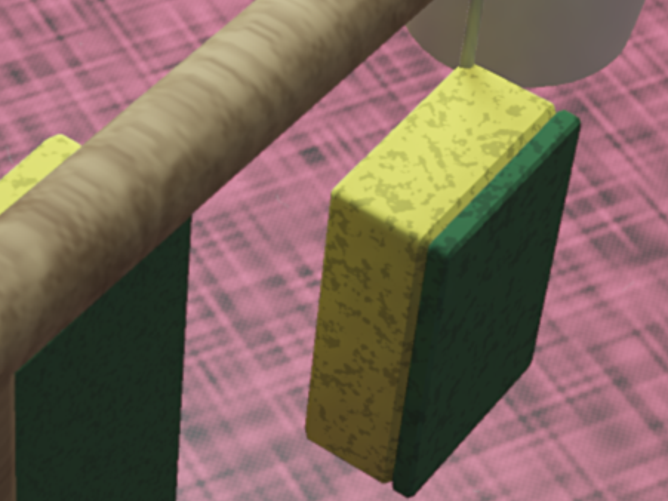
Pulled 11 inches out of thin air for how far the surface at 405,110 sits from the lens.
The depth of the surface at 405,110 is 42.3 inches.
